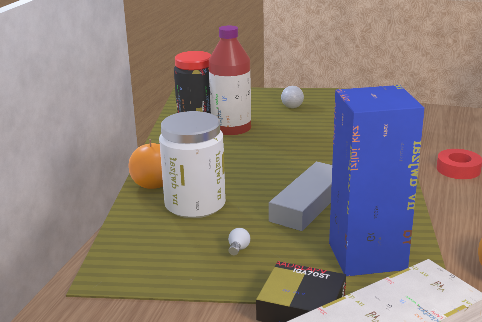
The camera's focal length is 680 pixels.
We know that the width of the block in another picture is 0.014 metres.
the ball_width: 0.039 metres
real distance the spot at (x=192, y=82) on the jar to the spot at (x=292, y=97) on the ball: 0.184 metres
